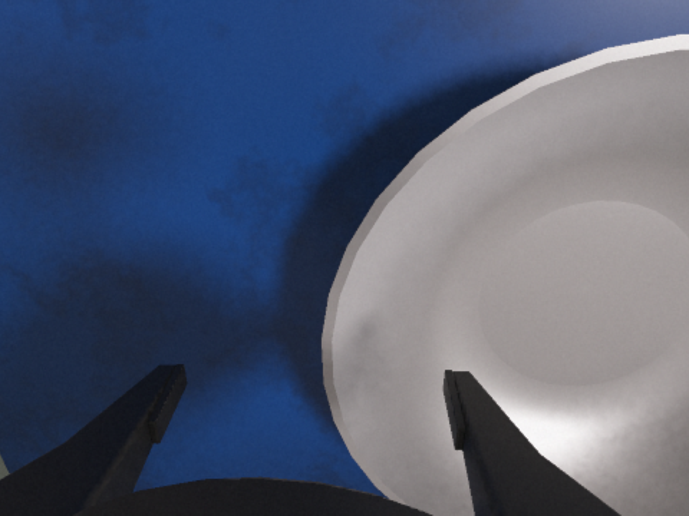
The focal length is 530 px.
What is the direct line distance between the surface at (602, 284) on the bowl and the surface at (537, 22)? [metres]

~0.09m

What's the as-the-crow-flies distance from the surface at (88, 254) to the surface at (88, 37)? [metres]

~0.07m

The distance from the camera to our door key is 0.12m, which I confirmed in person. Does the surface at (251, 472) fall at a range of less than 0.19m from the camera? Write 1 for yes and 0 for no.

0

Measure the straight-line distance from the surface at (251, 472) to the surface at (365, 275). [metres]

~0.13m

